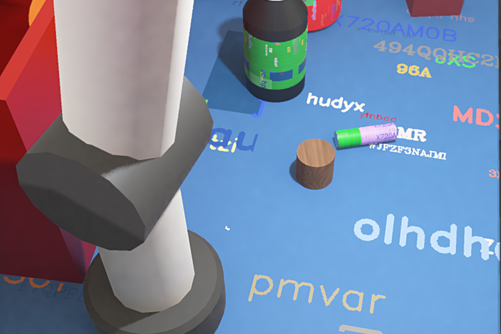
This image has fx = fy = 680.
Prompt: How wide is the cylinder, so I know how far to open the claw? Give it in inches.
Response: 1.1

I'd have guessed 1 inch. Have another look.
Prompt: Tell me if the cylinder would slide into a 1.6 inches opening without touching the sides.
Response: Yes.

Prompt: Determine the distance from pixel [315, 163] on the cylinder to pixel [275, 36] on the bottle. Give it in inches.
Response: 4.3

